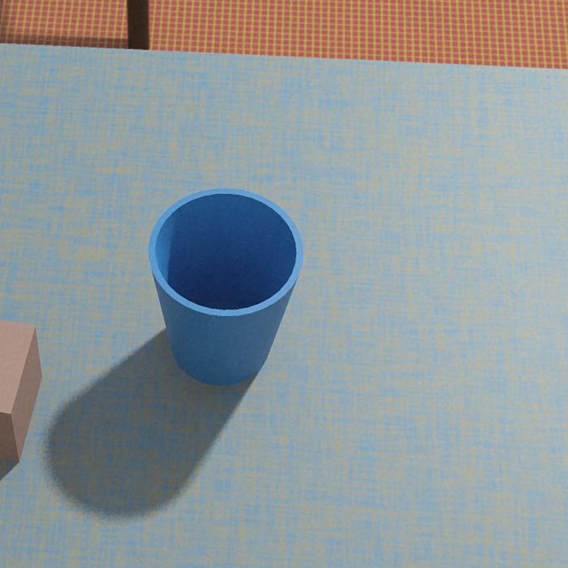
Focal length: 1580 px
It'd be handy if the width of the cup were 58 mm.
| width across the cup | 63 mm |
